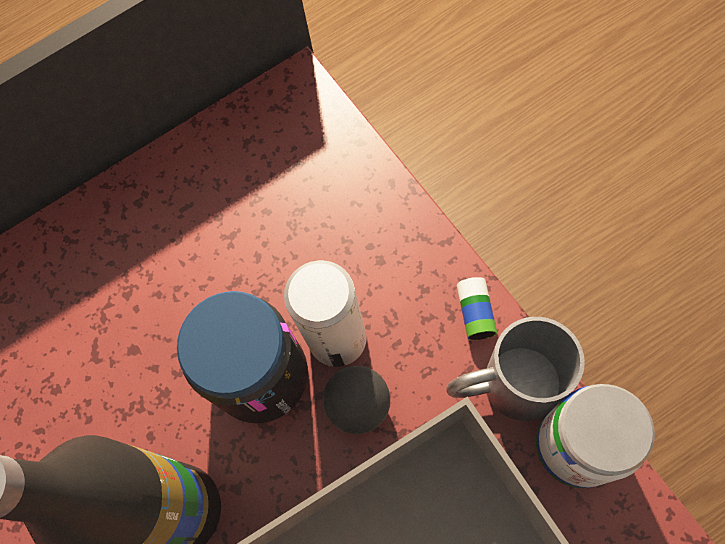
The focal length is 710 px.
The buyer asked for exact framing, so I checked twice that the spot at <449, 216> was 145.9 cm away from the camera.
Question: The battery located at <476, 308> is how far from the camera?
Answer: The camera is 62.1 cm from the battery located at <476, 308>.

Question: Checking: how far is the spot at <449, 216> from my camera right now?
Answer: The camera is 145.9 cm from the spot at <449, 216>.

